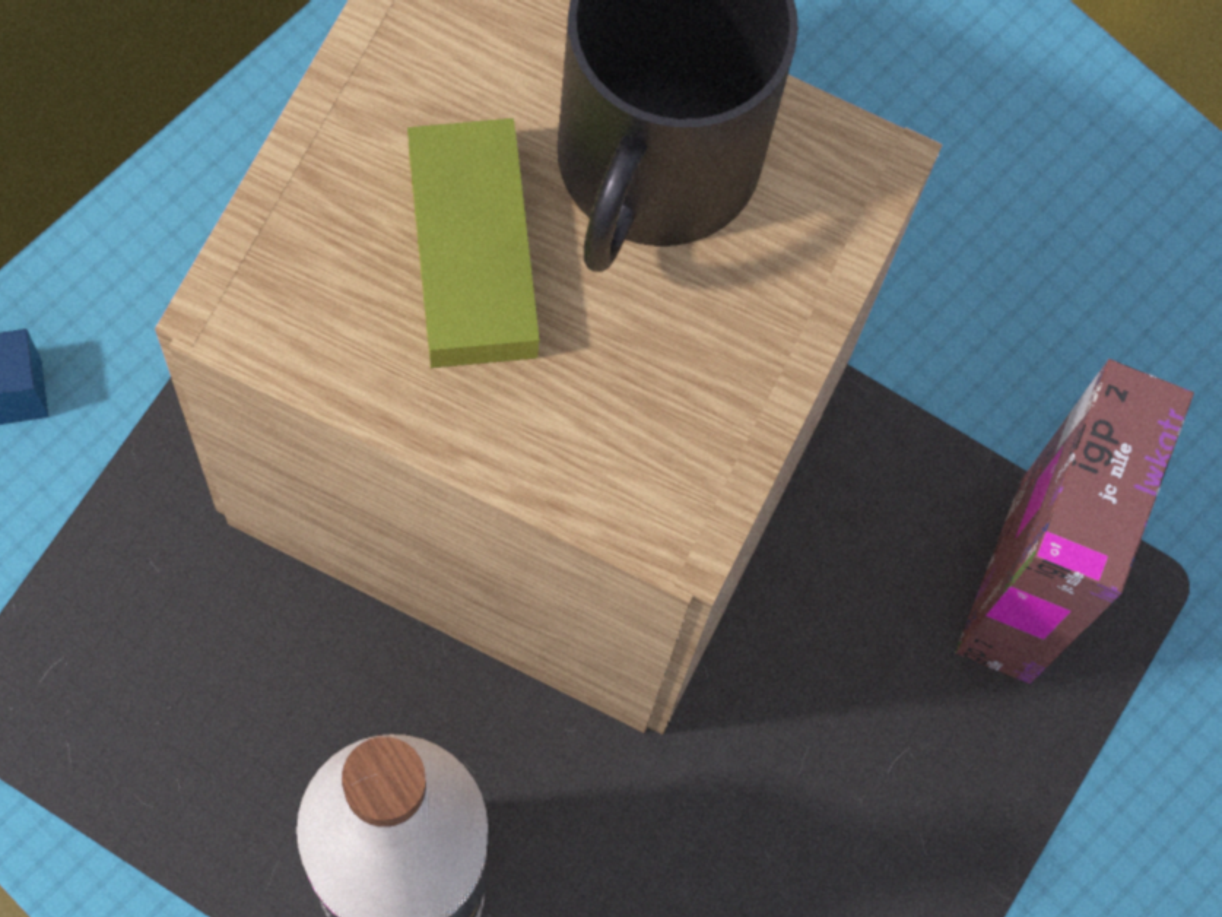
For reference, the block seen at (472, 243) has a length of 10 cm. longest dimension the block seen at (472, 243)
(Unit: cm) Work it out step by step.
Actual size = 10.0 cm (your figure)
So the length is 10.0 cm.
